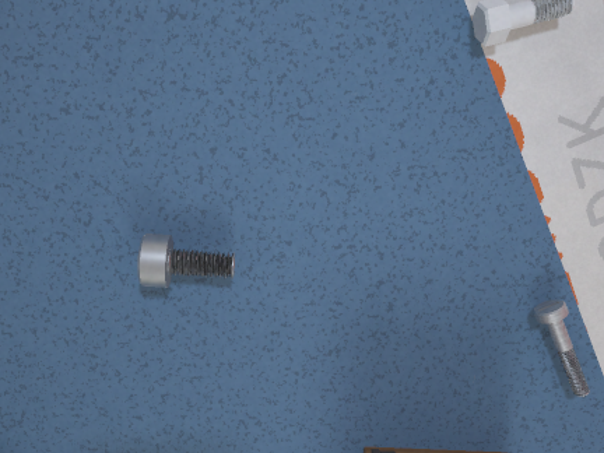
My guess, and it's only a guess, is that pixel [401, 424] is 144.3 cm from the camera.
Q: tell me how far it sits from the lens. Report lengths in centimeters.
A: Looks like 22.8 centimetres.
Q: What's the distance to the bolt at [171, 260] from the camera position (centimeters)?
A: Somewhere near 19.8 centimetres.
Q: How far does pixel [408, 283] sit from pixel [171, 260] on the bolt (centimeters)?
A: Looks like 9 centimetres.
